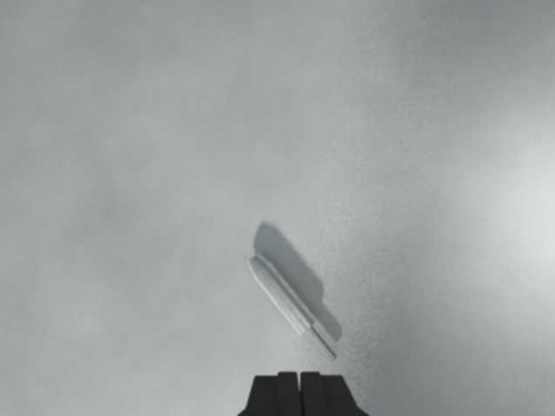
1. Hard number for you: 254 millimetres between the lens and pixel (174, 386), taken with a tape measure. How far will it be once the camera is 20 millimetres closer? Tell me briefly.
Going by the figure you gave, it's 234 millimetres.
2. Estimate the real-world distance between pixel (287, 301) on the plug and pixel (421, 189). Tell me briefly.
Straight line: 79 millimetres.
